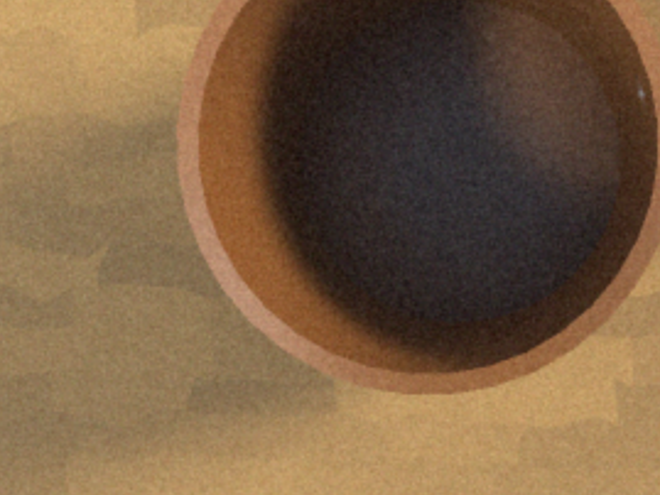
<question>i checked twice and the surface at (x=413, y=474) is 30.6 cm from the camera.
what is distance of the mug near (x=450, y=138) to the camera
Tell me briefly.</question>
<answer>30 cm from the camera.</answer>
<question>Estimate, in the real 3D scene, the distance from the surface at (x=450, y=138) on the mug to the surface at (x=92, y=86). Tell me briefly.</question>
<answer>It comes to 6.8 cm.</answer>
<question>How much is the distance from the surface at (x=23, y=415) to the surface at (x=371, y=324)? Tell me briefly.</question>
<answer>I get 8.5 cm.</answer>
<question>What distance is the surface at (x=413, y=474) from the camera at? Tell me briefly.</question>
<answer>It's 30.6 cm away.</answer>
